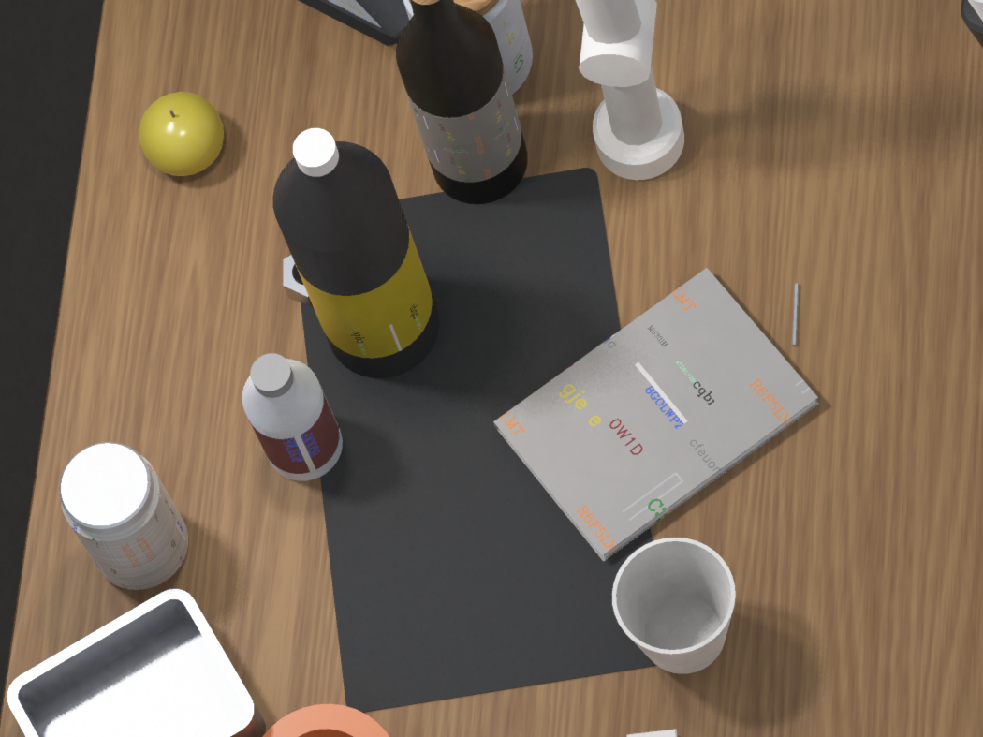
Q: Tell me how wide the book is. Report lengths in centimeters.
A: 14 centimeters
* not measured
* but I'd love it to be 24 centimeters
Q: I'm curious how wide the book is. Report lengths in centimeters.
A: 14 centimeters
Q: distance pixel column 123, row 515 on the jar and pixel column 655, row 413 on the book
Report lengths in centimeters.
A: 41 centimeters
